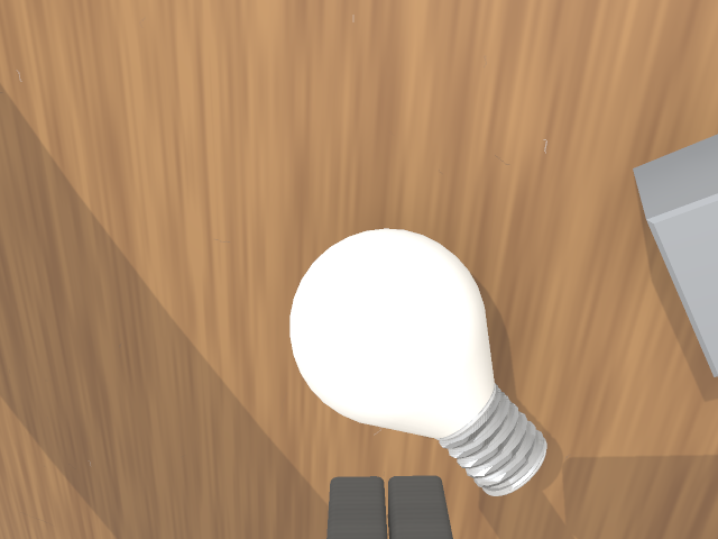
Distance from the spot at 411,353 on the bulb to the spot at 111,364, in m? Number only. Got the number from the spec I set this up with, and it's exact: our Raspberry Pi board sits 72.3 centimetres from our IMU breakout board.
0.169

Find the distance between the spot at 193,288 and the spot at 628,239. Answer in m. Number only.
0.156

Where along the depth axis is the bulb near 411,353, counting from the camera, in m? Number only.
0.159

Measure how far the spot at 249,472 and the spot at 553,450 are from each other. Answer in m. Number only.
0.132

